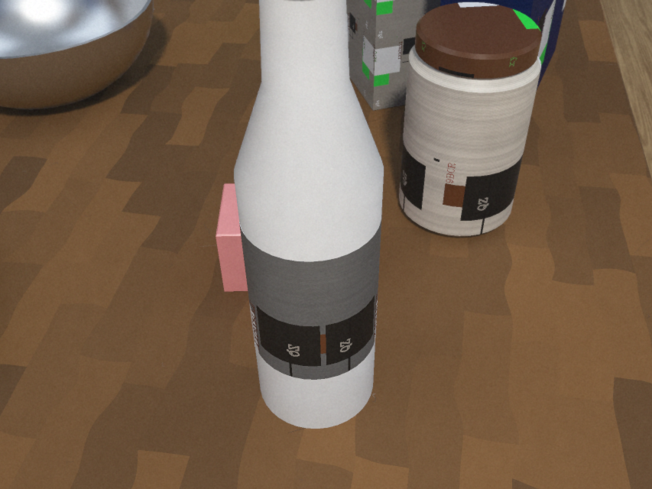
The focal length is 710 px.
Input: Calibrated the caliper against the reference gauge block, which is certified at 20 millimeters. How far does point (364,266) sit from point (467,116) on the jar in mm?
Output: I'd say 143 millimeters.
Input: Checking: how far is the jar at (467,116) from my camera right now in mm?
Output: The depth is 394 millimeters.
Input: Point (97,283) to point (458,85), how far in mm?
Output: Approximately 243 millimeters.
